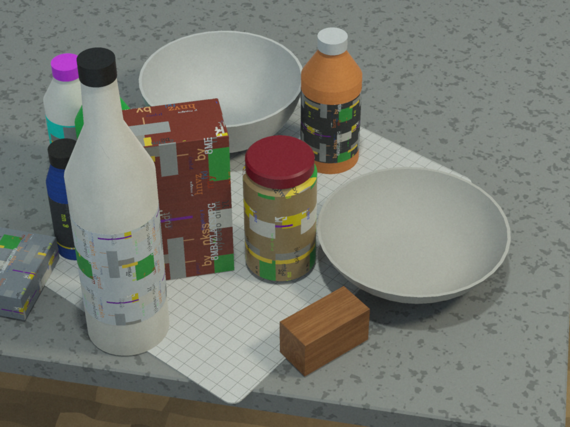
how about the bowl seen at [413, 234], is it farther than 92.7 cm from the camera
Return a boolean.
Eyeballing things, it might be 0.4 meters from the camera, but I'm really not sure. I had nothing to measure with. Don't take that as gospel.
true

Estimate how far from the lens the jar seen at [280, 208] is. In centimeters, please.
roughly 116.5 cm

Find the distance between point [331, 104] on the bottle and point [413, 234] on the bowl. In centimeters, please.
roughly 15.5 cm

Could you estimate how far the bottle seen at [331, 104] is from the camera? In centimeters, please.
roughly 129.4 cm

